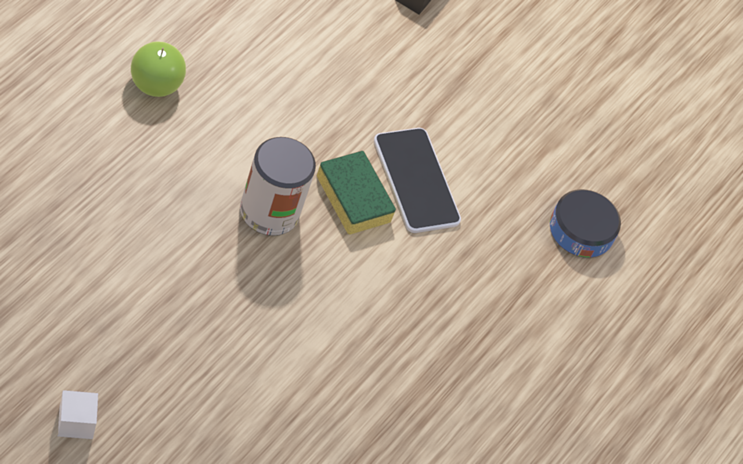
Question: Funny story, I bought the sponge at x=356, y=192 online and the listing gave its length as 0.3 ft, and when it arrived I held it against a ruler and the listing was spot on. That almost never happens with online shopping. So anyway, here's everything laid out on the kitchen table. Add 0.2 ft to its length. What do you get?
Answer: 0.5 ft.

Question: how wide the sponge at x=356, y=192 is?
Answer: Around 0.2 ft.

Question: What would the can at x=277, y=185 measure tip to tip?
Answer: Around 0.4 ft.

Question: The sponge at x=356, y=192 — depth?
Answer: Around 7.9 ft.

